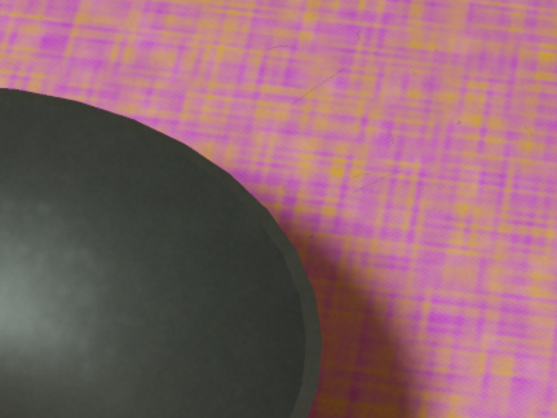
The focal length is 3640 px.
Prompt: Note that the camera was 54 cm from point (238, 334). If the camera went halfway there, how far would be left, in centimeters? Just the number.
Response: 27

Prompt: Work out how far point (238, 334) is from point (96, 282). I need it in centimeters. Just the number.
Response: 2.9

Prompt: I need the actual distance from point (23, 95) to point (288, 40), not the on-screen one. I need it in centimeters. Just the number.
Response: 8.7

